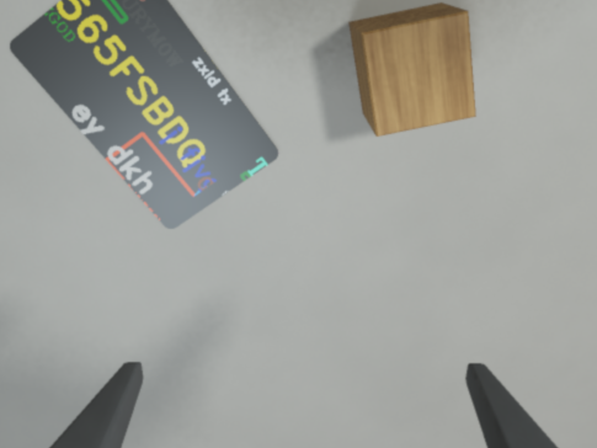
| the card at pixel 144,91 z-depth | 22.2 centimeters |
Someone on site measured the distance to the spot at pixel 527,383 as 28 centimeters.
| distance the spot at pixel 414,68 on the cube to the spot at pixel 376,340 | 12.5 centimeters |
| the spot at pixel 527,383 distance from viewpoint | 28 centimeters |
